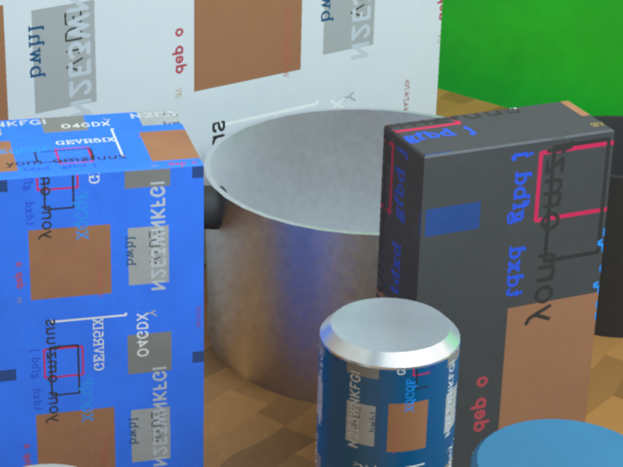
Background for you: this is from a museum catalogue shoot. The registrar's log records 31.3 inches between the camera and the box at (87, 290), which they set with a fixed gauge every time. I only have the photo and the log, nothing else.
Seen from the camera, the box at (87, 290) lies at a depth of 31.3 inches.
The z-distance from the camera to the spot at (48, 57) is 38.8 inches.
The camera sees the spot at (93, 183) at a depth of 30.5 inches.
